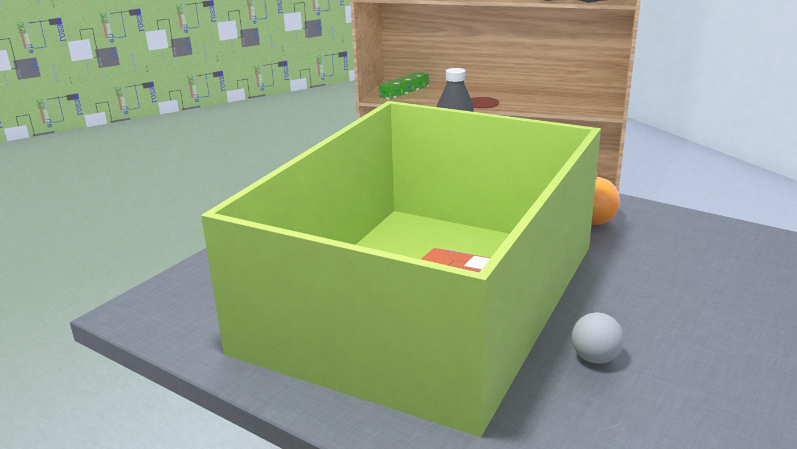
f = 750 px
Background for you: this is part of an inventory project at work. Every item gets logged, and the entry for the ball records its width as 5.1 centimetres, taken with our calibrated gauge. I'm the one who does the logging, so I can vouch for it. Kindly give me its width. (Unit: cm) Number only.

5.1

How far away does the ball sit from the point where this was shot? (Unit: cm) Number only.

75.6

